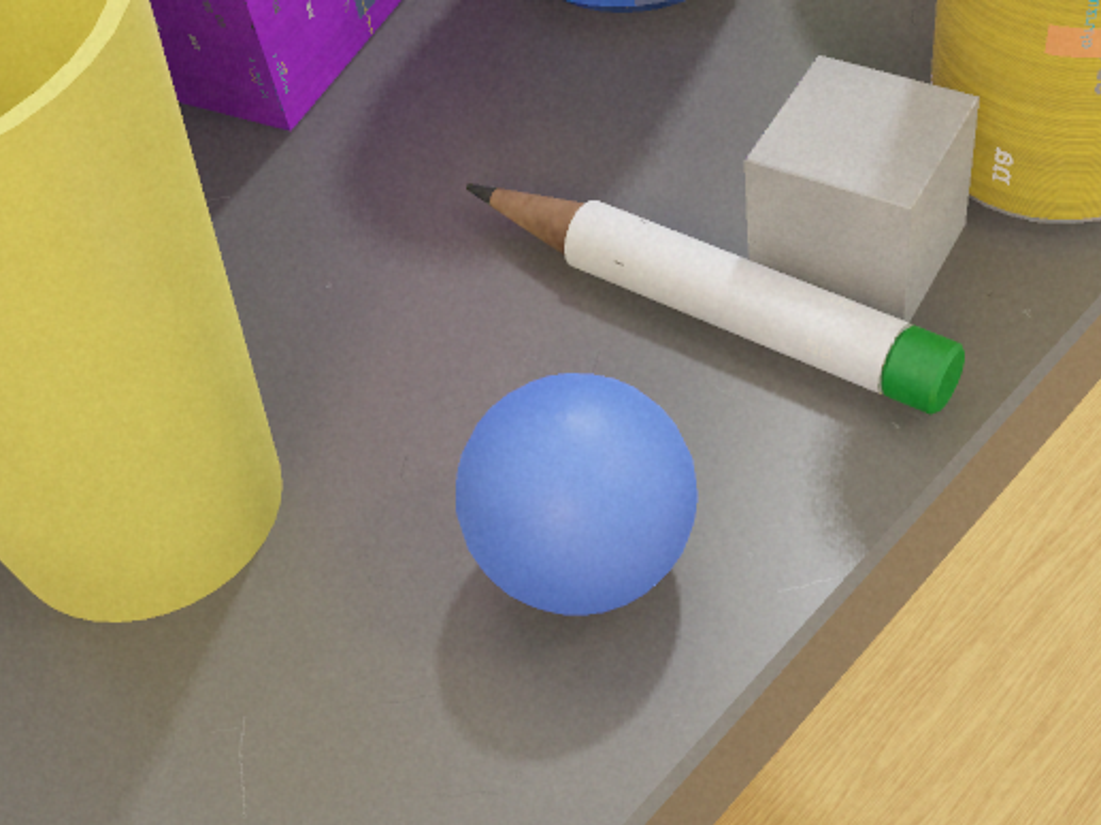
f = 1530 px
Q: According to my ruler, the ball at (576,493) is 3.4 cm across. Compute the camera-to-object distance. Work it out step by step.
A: Actual size = 3.4 cm (from the question)
Opposite edges: (469, 440), (682, 546)
Size in the image = √((682 − 469)² + (546 − 440)²) = 238 px
Depth = focal length × actual size ÷ size in the image = 1530 × 3.4 ÷ 238 = 21.9 cm
